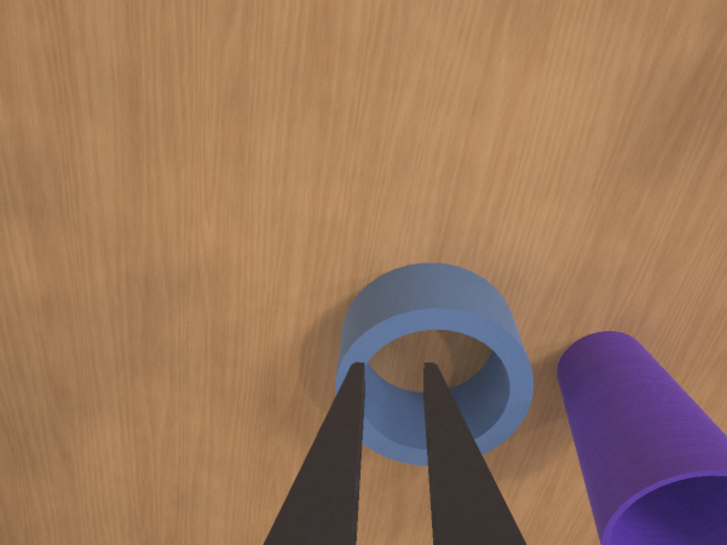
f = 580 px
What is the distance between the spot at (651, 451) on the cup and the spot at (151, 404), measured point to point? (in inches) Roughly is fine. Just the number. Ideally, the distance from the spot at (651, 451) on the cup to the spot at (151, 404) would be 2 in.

11

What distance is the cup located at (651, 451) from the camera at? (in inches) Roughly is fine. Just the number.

9

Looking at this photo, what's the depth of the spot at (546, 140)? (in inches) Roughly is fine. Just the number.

11

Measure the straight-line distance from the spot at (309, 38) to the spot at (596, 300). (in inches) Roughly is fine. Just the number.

8

